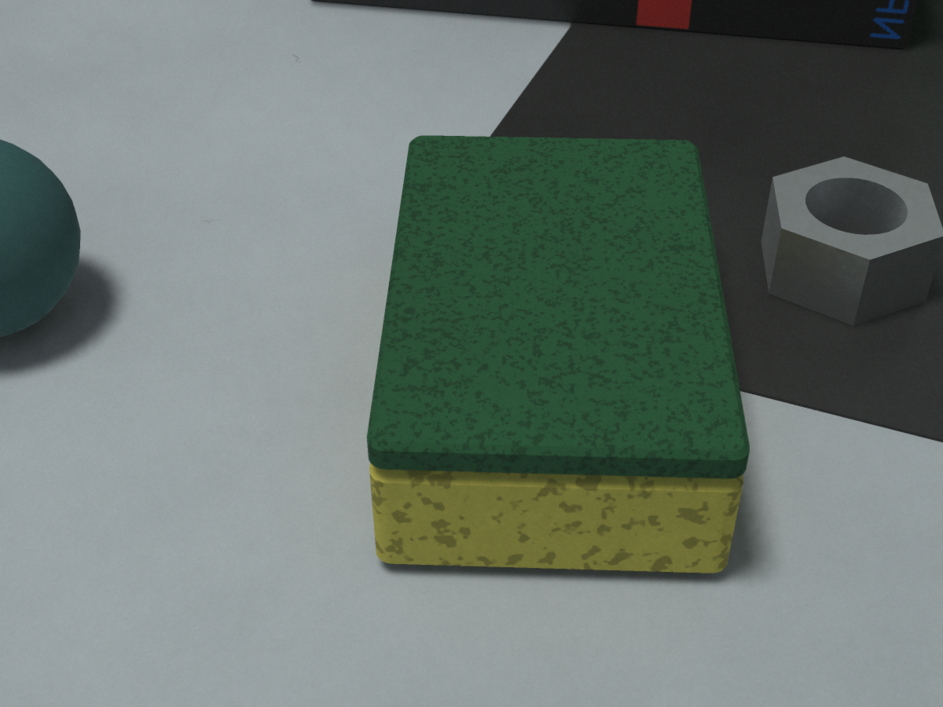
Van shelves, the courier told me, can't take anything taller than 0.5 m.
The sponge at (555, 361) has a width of 0.057 m.
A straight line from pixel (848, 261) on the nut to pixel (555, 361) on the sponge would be 0.077 m long.
